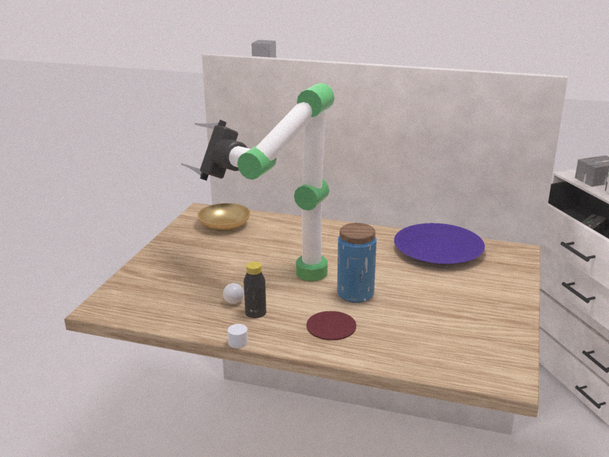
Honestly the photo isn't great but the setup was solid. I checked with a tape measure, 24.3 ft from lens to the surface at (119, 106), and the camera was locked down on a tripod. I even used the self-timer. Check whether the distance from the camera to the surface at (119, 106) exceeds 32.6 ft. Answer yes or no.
No.
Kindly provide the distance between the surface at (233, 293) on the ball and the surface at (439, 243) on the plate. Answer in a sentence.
The direct distance between the surface at (233, 293) on the ball and the surface at (439, 243) on the plate works out to 2.5 ft.
